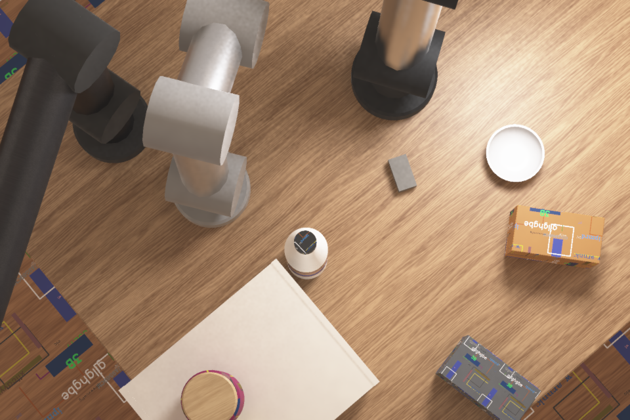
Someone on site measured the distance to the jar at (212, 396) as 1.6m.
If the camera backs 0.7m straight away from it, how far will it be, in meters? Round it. 2.3m
